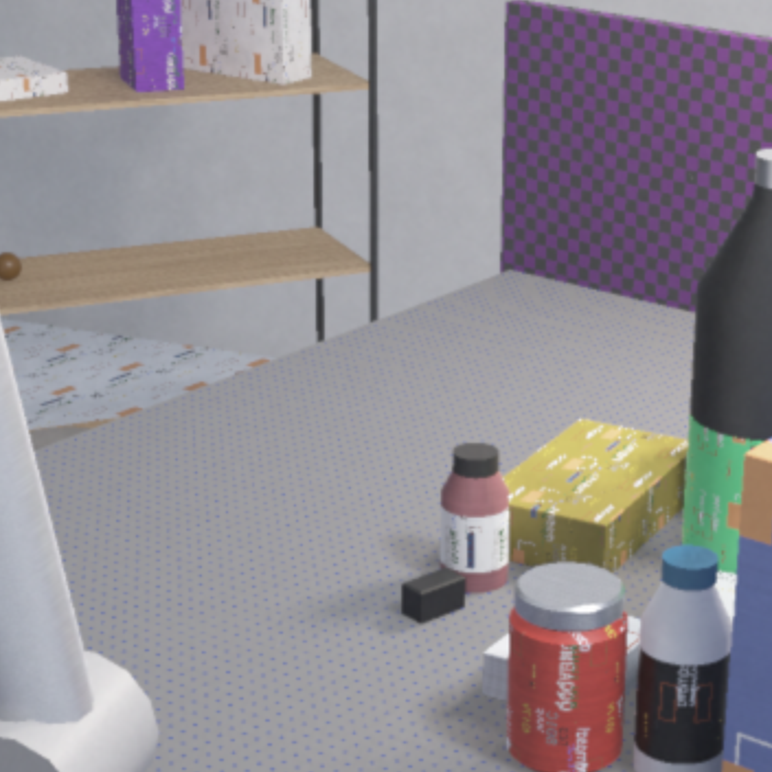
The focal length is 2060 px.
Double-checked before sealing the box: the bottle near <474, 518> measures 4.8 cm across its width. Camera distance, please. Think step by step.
Real span = 4.8 cm (from the question)
Edges: (441, 518), (507, 518)
Span in pixels = 507 − 441 = 66 px
Depth = focal length × real span ÷ span in pixels = 2060 × 4.8 ÷ 66 = 149.8 cm
